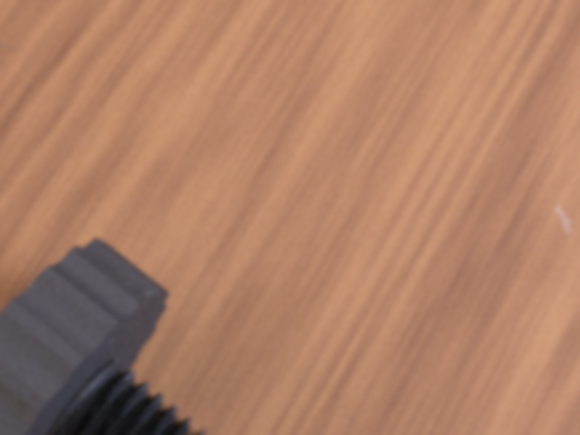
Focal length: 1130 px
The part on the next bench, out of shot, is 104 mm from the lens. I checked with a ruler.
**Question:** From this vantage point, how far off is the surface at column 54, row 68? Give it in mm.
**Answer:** roughly 236 mm

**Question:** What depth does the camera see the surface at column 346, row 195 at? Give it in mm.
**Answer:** roughly 231 mm

